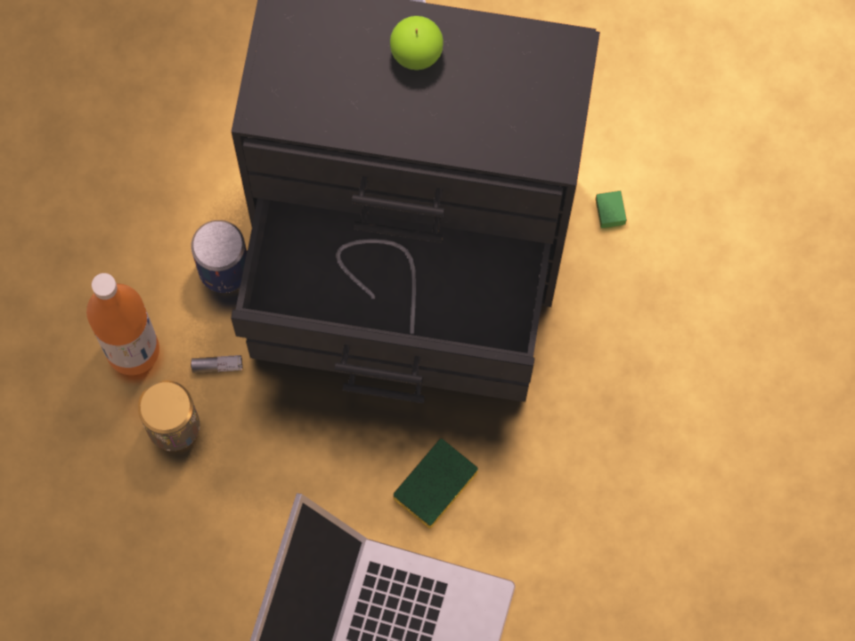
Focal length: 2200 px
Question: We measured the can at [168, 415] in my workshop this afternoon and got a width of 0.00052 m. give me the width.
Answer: That 0.00052 m doesn't fit this picture. I'd estimate 0.07 m.

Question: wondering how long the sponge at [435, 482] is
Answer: 0.11 m

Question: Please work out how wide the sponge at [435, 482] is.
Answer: 0.07 m

